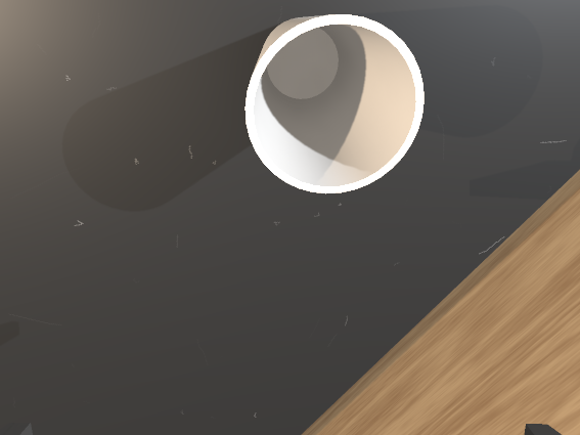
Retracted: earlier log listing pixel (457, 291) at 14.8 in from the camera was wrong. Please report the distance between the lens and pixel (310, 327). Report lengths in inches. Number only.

13.7

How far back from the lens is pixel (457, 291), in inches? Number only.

30.9

